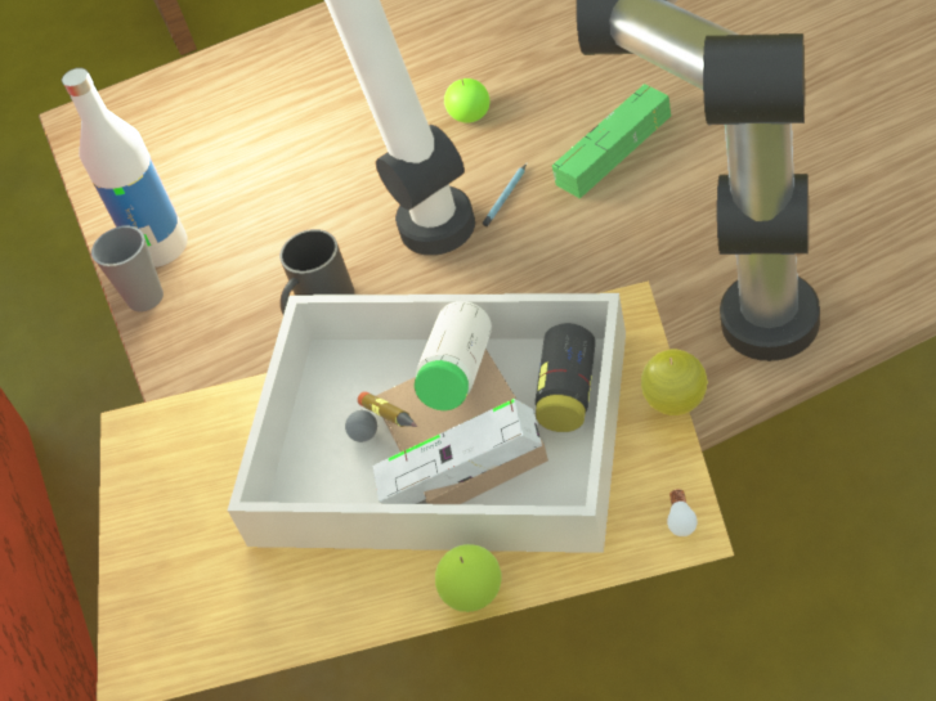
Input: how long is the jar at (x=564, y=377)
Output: ~0.13 m.
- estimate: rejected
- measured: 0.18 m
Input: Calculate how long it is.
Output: 0.18 m.
